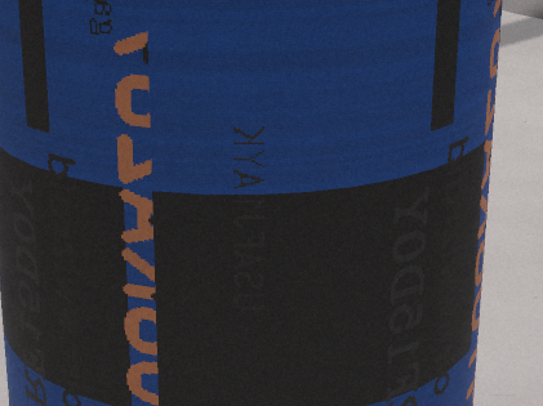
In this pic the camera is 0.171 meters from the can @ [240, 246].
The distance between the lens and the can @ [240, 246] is 0.171 meters.
